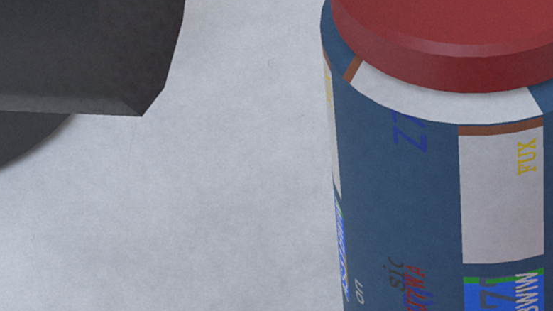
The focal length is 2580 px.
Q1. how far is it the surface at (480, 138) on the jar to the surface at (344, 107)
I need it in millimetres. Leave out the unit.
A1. 37

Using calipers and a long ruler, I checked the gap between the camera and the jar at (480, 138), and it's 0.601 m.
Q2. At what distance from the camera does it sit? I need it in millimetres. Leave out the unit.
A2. 601

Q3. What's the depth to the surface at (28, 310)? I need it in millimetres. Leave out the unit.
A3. 740

